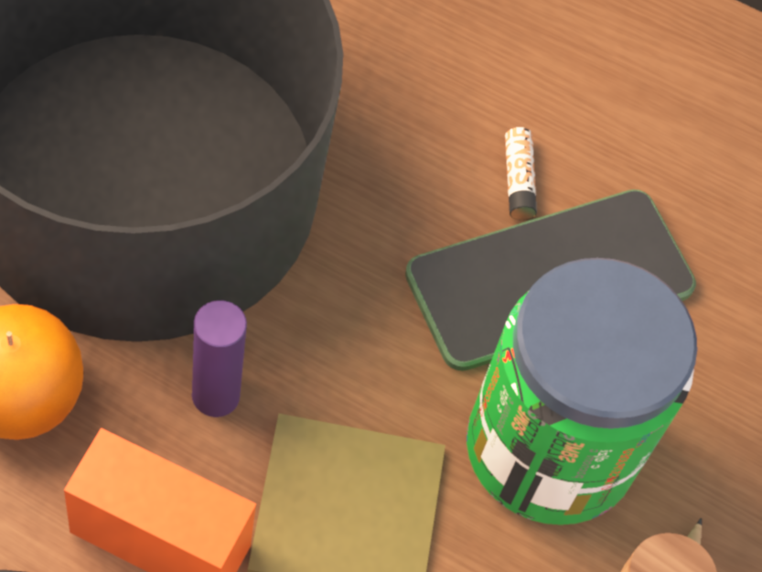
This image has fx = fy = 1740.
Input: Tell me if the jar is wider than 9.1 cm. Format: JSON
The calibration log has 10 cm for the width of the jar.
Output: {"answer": true}
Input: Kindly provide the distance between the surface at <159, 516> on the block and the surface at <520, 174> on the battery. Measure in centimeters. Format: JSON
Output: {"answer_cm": 34.9}
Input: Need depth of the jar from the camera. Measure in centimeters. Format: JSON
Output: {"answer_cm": 90.3}
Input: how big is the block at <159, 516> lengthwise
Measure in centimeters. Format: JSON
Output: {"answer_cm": 10.7}
